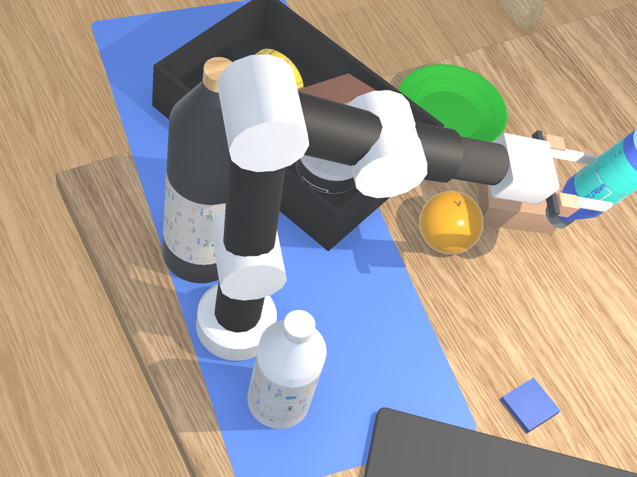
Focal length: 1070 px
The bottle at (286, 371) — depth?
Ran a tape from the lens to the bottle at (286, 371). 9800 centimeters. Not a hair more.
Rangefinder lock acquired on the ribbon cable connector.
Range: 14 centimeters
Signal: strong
It looks closer to 104 centimeters, so I'd double-check that 9800 centimeters.
